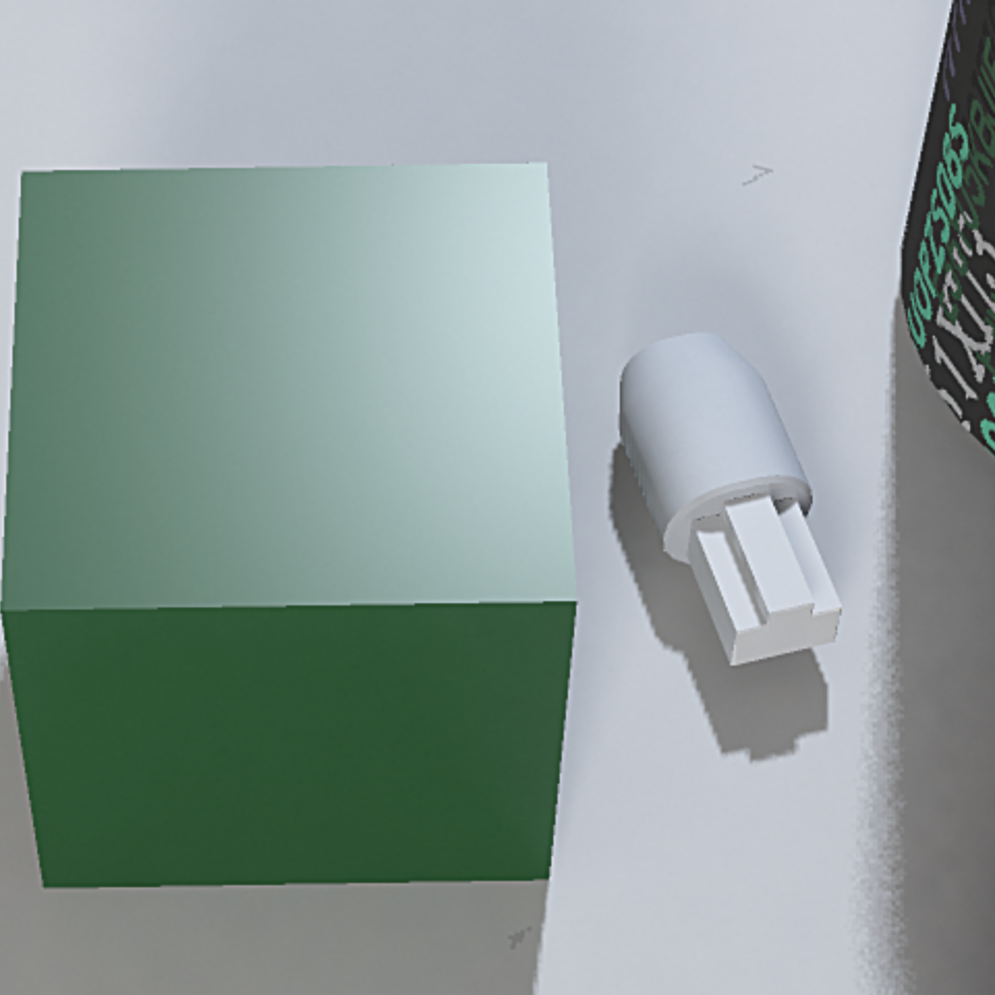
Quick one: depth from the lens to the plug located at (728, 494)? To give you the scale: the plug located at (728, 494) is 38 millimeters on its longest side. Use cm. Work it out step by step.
Physical span = 3.8 cm, as given
Edges: (666, 338), (790, 652)
Span in the image = sqrt((790 - 666)^2 + (652 - 338)^2) = 338 px
Focal length ≈ 3370 px
Distance from the camera = focal length * physical span / span in the image = 3370 * 3.8 / 338 = 37.9 cm
